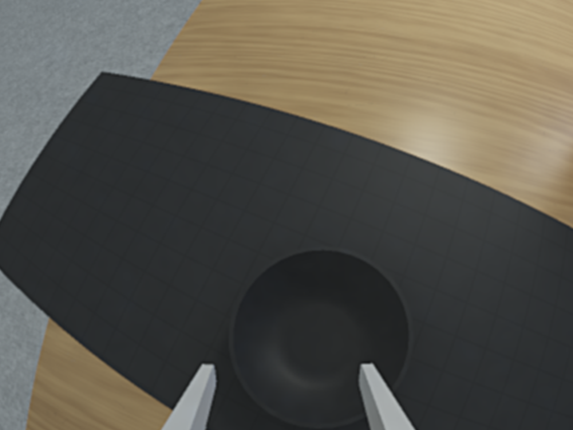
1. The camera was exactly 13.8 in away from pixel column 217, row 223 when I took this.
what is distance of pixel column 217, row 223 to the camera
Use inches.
13.8
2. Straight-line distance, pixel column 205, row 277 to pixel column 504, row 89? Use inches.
17.3
